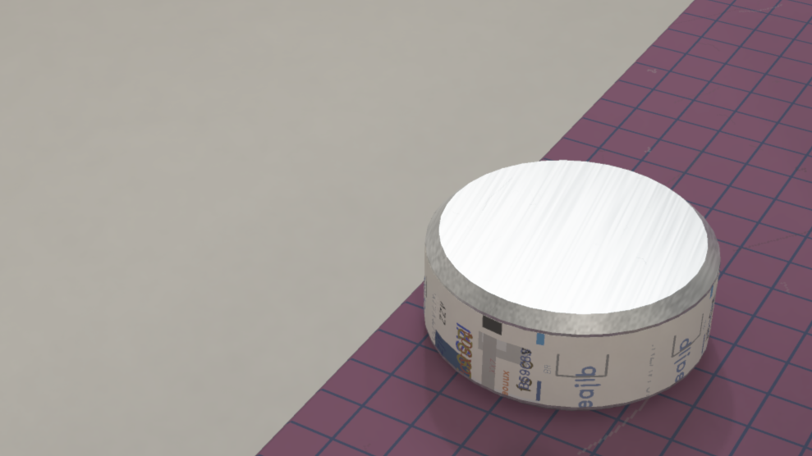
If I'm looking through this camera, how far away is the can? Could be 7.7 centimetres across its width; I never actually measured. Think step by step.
Real span ≈ 8.2 cm
Opposite edges: (425, 283), (716, 288)
Span in pixels = √((716 - 425)² + (288 - 283)²) = 291 px
Focal length ≈ 1540 px
Depth = focal length · real span / span in pixels = 1540 · 8.2 / 291 = 43.4 cm
